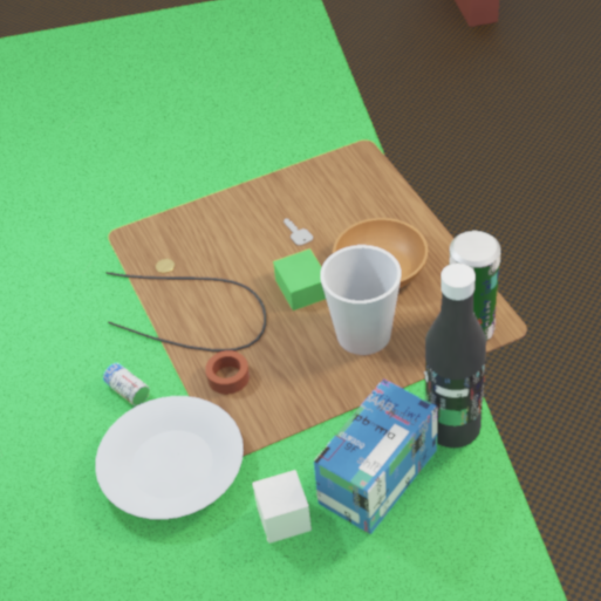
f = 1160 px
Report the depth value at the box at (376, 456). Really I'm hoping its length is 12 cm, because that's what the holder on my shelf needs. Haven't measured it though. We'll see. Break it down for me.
Actual span ≈ 14.4 cm
Endpoints: (332, 511), (420, 397)
Span in pixels = √((420 - 332)² + (511 - 397)²) = 144 px
Depth = focal length × actual span / span in pixels = 1160 × 14.4 / 144 = 116.0 cm
